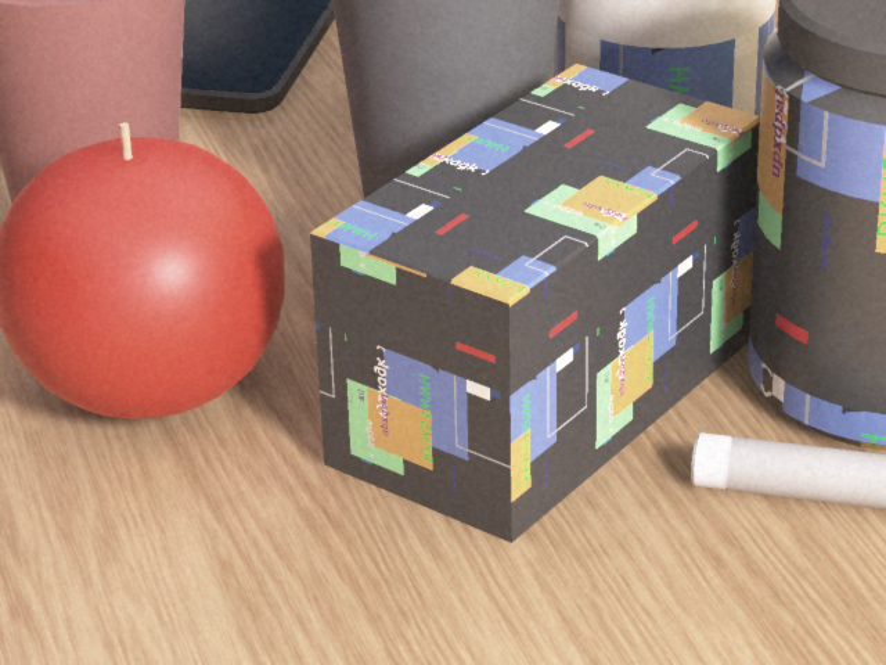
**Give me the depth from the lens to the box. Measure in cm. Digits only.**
61.3

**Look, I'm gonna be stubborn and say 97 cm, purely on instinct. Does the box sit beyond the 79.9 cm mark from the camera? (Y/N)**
N

